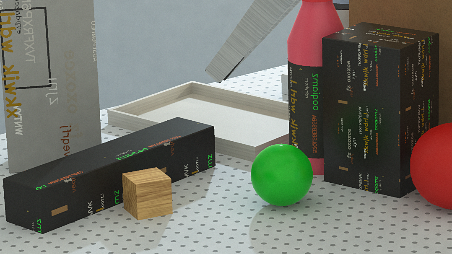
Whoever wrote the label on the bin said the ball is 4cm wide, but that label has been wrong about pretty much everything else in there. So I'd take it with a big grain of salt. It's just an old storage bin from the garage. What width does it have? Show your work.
Distance ≈ 127.5 cm
Endpoints: (250, 174), (312, 174)
Span in the image = 312 − 250 = 62 px
Focal length ≈ 1570 px
True span = distance × span in the image ÷ focal length = 127.5 × 62 ÷ 1570 = 5.0 cm
